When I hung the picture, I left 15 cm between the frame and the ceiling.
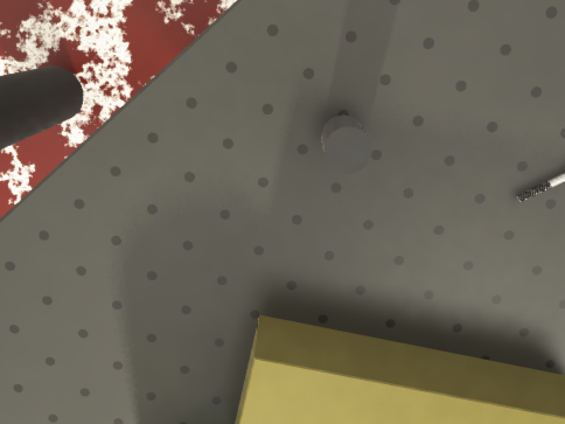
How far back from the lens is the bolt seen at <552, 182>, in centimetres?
Around 36 cm
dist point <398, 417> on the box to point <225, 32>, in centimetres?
Around 24 cm
